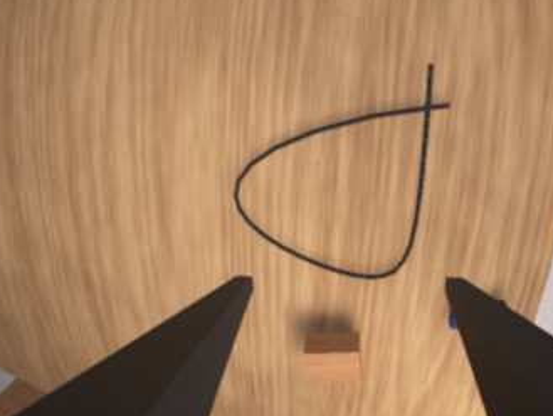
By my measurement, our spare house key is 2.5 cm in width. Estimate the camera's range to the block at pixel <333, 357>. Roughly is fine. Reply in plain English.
That's 29 cm.
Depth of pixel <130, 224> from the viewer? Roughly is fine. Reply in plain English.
33 cm from the camera.
